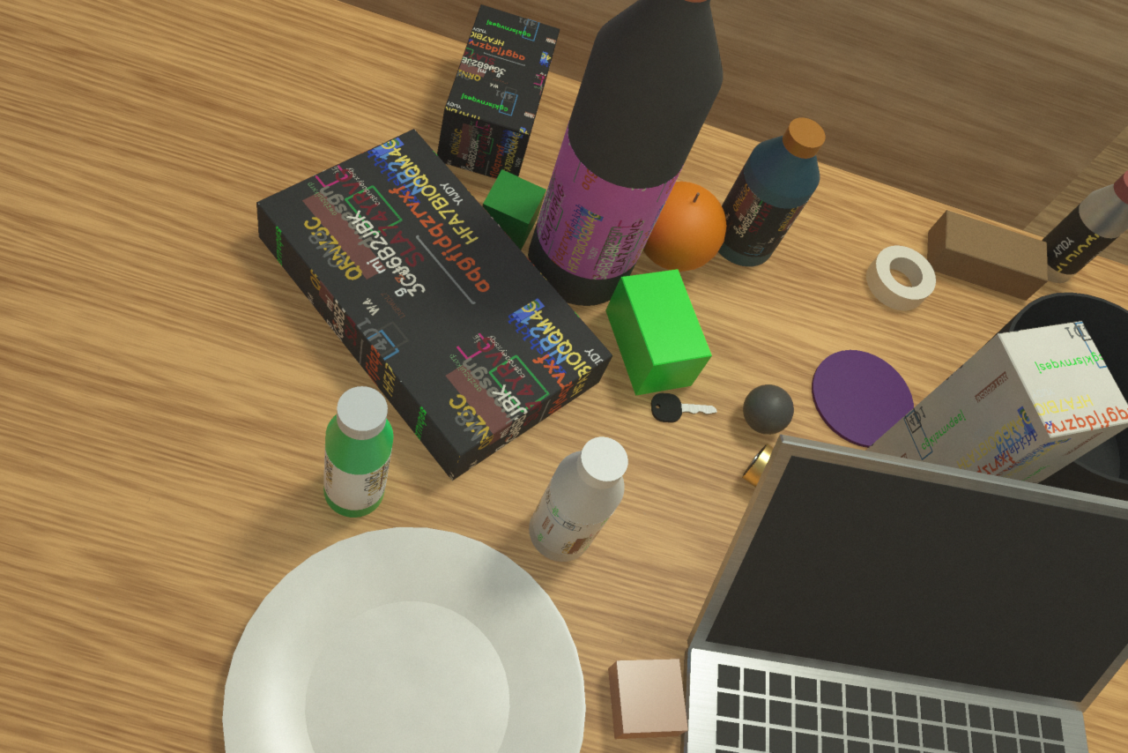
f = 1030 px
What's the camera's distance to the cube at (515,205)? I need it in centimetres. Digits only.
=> 83.6
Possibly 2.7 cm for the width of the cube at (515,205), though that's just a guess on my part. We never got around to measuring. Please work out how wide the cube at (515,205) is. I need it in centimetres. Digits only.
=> 4.4
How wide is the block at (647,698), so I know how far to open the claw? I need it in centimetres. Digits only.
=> 4.9
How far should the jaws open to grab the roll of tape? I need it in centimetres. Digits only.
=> 5.6
